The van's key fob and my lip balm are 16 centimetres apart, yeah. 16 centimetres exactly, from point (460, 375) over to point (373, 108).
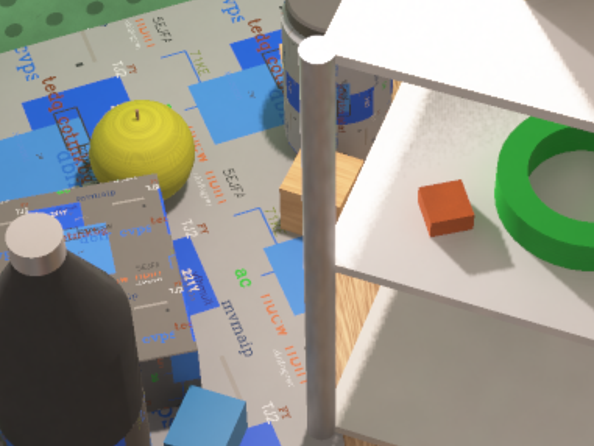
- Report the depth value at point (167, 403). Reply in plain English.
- The depth is 95 centimetres.
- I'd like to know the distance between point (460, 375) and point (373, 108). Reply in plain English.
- It comes to 16 centimetres.
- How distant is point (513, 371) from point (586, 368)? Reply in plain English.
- I get 4 centimetres.
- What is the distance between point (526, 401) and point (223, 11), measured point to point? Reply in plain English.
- It comes to 33 centimetres.
